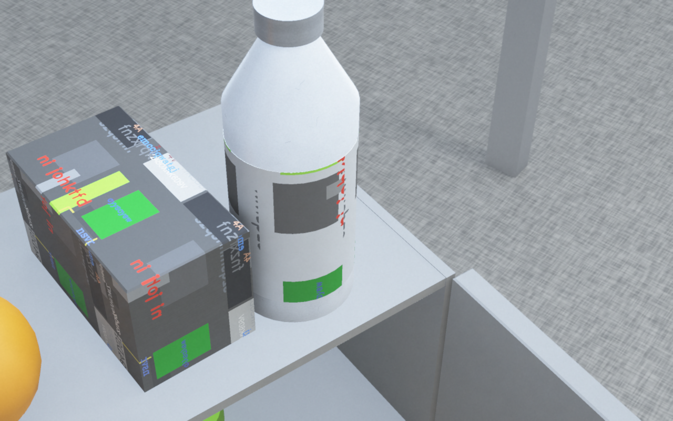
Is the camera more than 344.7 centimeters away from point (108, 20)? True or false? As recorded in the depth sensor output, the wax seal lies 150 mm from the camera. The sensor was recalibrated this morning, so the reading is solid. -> False.
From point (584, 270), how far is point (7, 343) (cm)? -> ~189.8 centimeters.
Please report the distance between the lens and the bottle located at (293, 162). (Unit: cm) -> ~45.7 centimeters.
